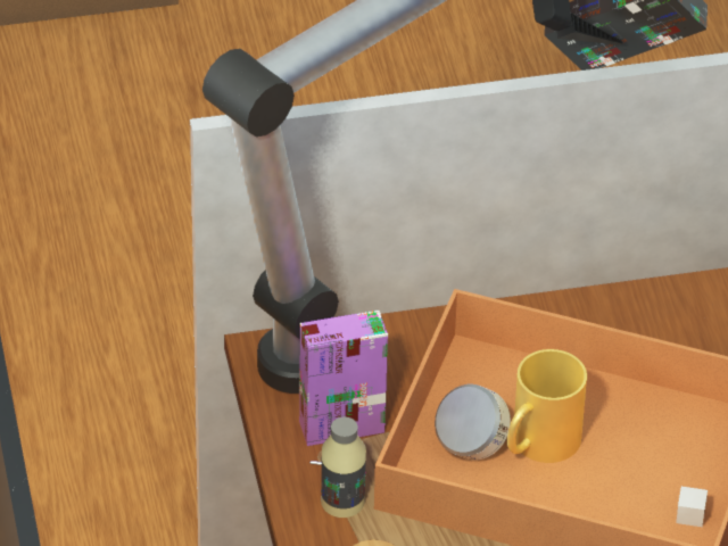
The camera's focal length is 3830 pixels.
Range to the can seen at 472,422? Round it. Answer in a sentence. The camera depth at the can seen at 472,422 is 442 cm.
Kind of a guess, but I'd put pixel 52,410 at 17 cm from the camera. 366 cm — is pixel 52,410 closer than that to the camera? no
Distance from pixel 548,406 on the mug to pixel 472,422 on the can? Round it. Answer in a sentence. Measured in 3D, the distance from pixel 472,422 on the can to pixel 548,406 on the mug is 10 cm.
